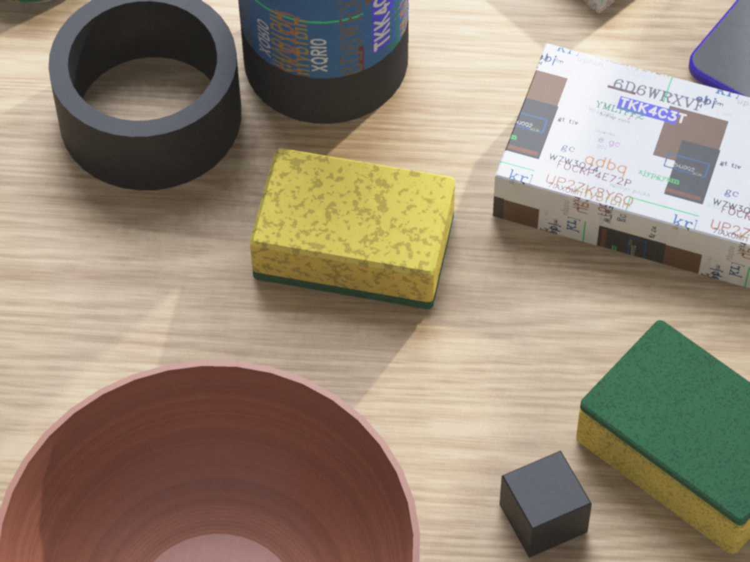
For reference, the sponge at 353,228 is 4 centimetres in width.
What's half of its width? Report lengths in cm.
2 centimetres
